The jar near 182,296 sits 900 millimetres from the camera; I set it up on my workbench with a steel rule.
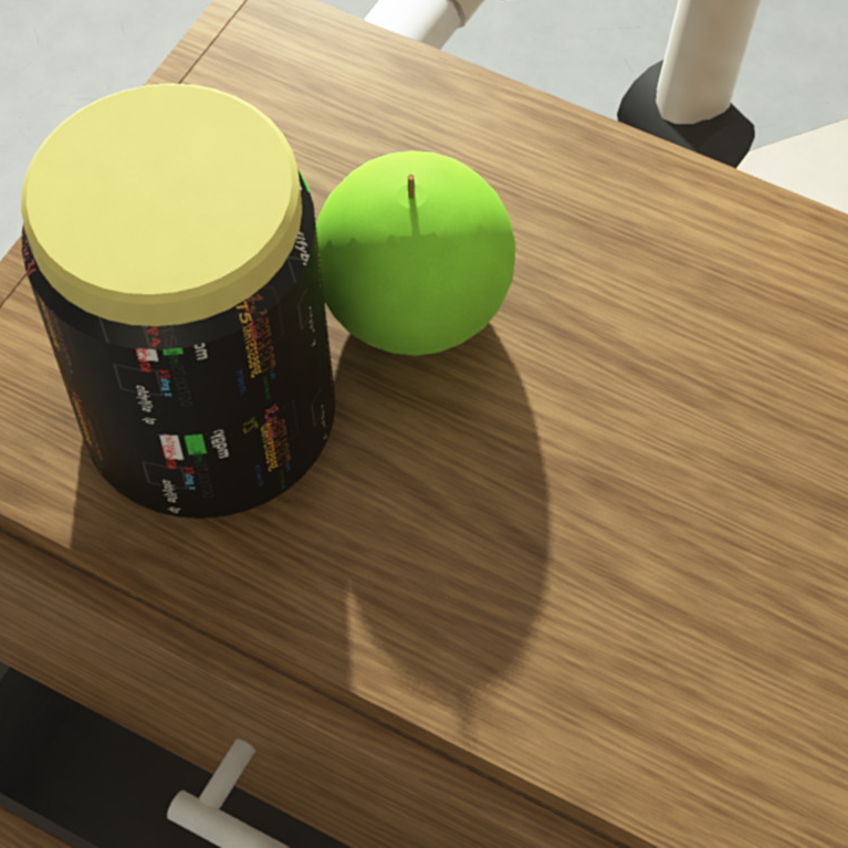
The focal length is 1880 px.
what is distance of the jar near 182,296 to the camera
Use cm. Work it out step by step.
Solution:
Depth = 90.0 cm (as stated)
There's nothing to calculate: the depth is 90.0 cm.
